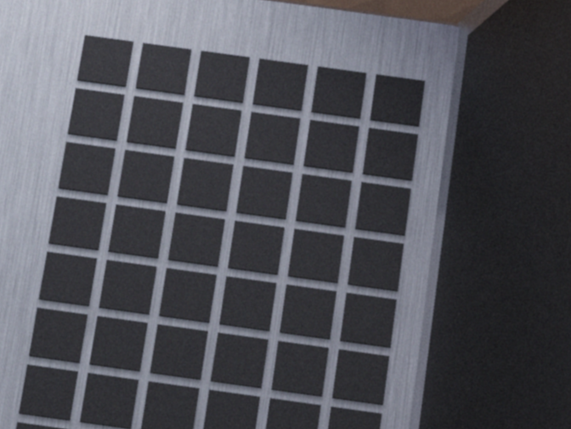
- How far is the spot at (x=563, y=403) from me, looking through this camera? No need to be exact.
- about 88 cm
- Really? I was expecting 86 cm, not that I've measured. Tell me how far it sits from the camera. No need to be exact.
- about 88 cm
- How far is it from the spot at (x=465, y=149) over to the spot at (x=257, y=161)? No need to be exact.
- about 7 cm
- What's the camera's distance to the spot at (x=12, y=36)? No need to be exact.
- about 104 cm
